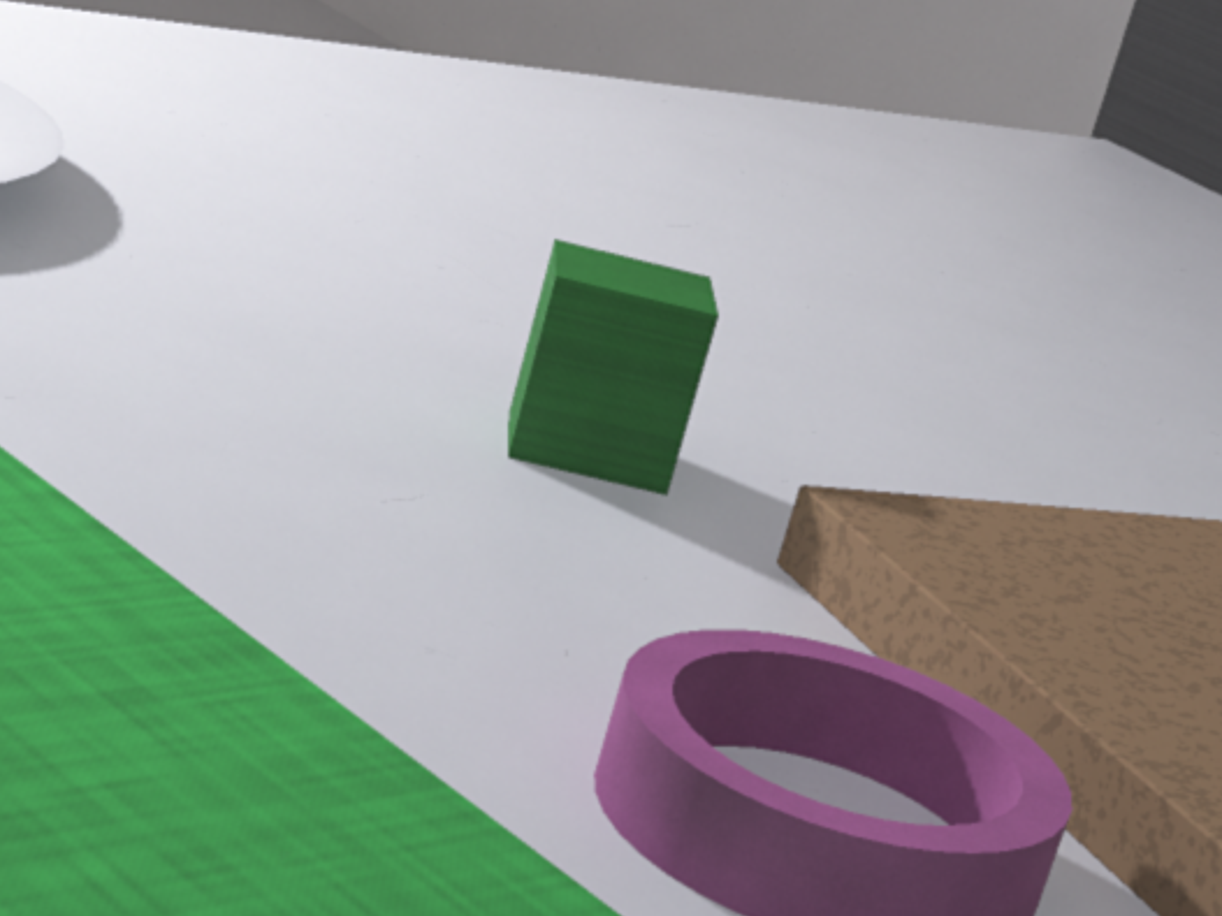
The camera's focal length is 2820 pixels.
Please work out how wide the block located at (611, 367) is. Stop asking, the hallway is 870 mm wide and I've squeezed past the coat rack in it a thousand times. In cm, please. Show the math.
Distance from the camera ≈ 76.6 cm
Opposite edges: (528, 347), (696, 389)
Apparent size = √((696 − 528)² + (389 − 347)²) = 173 px
Actual size = distance from the camera × apparent size ÷ focal length = 76.6 × 173 ÷ 2820 = 4.7 cm
